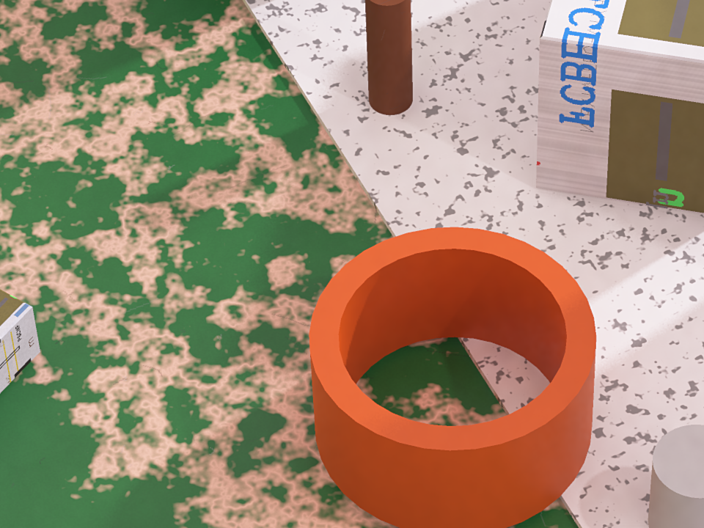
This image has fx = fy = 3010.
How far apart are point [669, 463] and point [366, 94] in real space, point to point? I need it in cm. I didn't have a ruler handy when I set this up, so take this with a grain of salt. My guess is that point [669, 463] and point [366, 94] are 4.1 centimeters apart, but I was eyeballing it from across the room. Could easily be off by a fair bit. 22.7 centimetres
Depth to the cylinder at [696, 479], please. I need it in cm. 97.9 centimetres
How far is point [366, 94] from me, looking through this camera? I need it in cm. 114.2 centimetres
